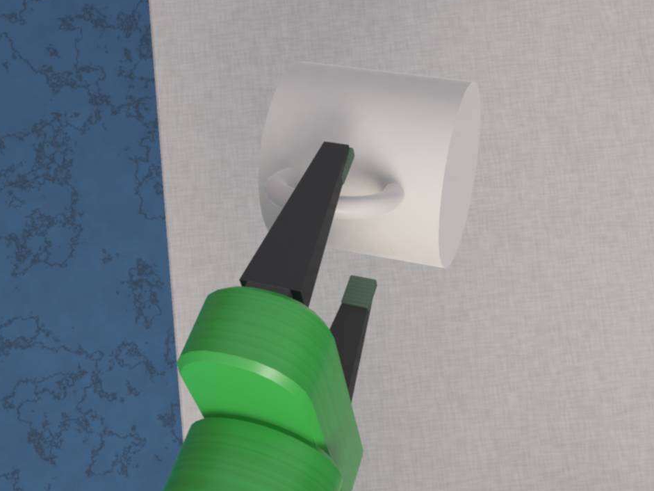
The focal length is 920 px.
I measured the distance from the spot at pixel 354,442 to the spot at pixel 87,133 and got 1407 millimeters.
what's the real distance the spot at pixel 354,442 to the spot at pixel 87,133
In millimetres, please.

1407 millimeters

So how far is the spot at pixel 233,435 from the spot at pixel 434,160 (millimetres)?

158 millimeters

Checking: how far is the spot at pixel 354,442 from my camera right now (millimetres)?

426 millimeters

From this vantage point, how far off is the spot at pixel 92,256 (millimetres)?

1685 millimeters

